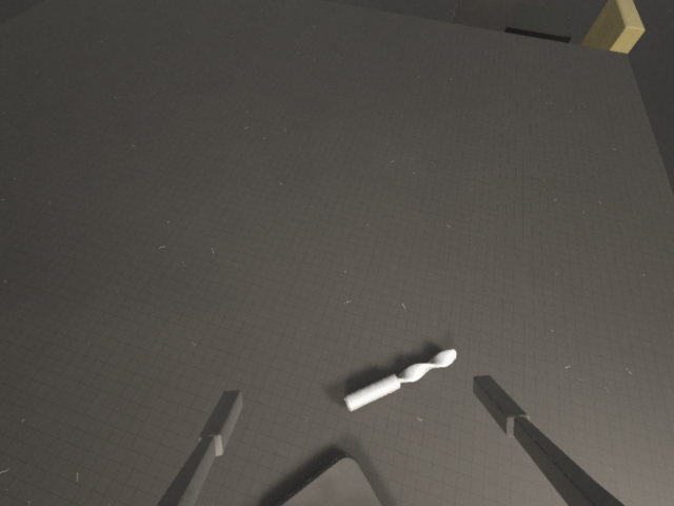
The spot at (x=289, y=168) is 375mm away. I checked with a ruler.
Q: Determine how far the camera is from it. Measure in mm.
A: 375mm
